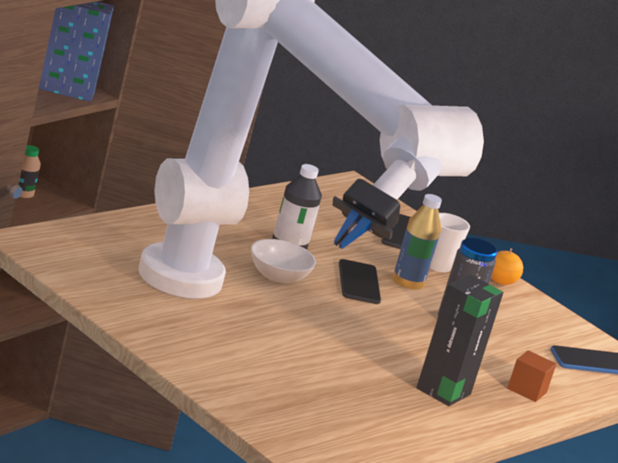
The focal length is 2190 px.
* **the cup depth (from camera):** 3.9 metres
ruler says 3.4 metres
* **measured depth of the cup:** 3.4 metres
